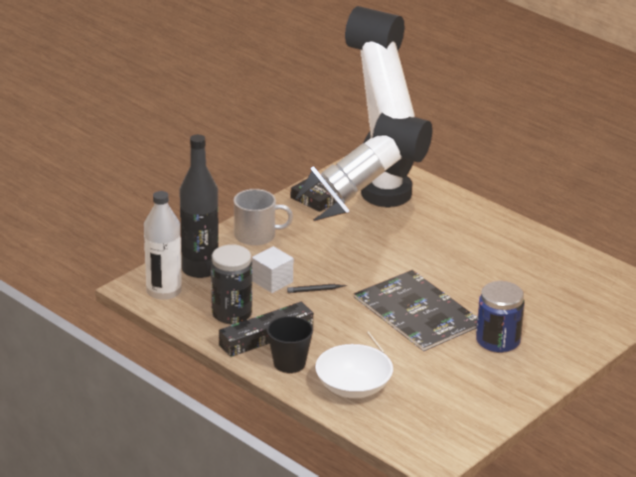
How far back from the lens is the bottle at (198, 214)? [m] The depth at the bottle at (198, 214) is 3.34 m.
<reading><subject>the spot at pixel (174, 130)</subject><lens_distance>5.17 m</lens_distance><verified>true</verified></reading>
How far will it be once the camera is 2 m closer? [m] It works out to 3.17 m.
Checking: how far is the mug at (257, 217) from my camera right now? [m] The z-distance from the camera to the mug at (257, 217) is 3.5 m.
